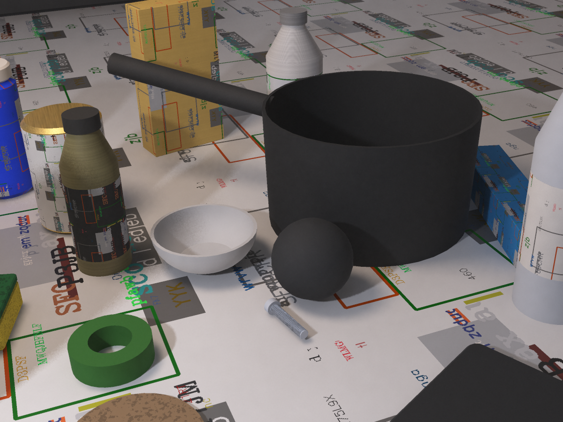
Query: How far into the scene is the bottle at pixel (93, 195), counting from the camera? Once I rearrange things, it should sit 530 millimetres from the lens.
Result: 601 millimetres
